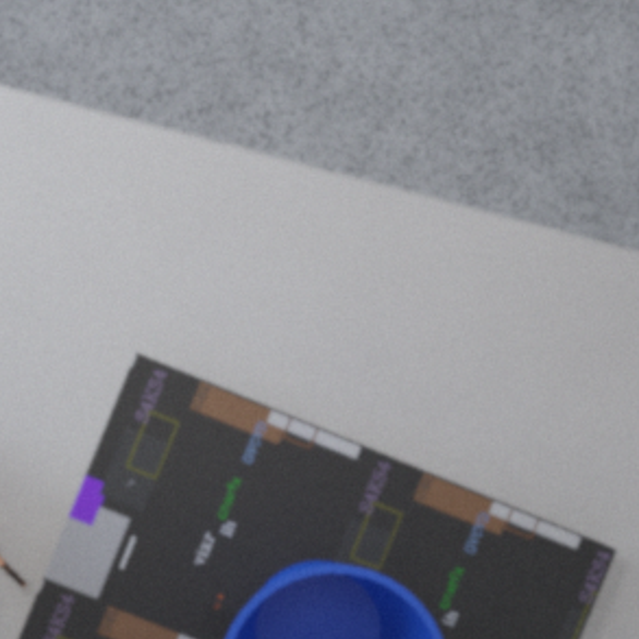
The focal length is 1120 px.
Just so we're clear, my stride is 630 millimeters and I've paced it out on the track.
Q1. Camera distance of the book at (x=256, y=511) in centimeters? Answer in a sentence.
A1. I'd say 49.7 cm.

